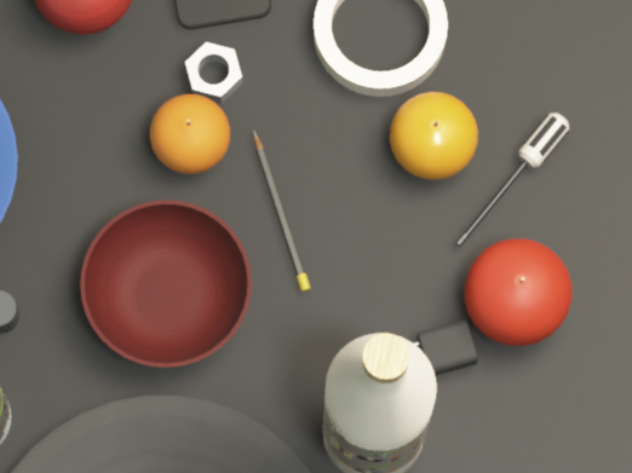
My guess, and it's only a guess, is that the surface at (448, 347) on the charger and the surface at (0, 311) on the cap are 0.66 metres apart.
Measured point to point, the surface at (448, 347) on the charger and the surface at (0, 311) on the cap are 0.33 metres apart.
